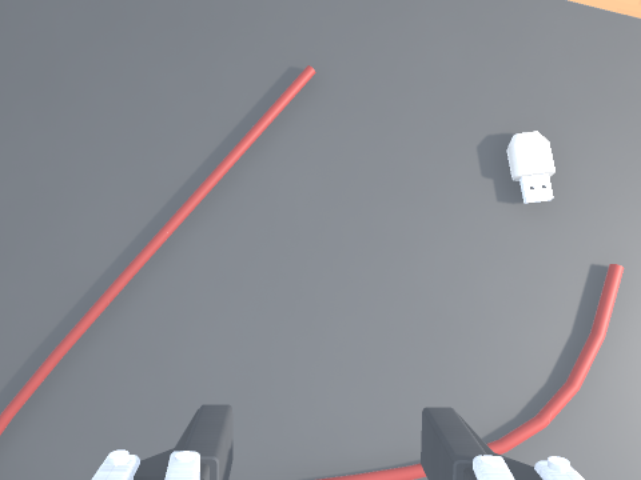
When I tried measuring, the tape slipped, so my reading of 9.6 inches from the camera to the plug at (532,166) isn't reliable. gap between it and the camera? About 10.7 inches
